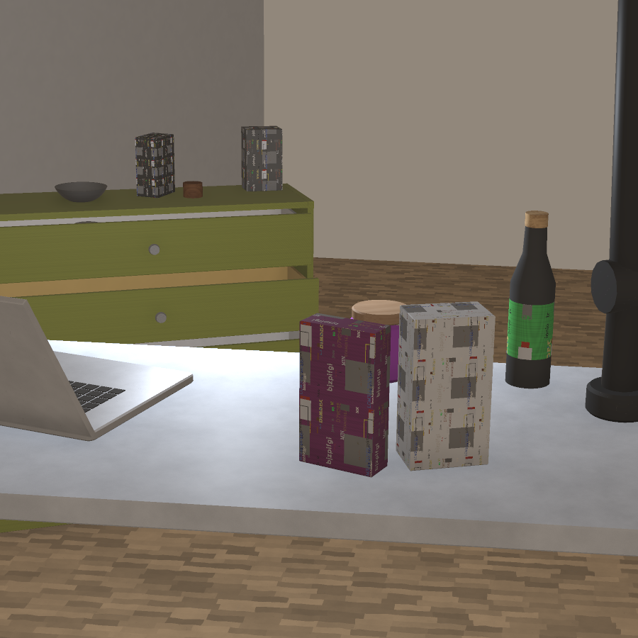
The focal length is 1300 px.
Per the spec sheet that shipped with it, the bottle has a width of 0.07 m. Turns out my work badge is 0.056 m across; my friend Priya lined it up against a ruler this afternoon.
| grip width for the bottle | 0.07 m. |
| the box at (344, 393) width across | 0.12 m. |
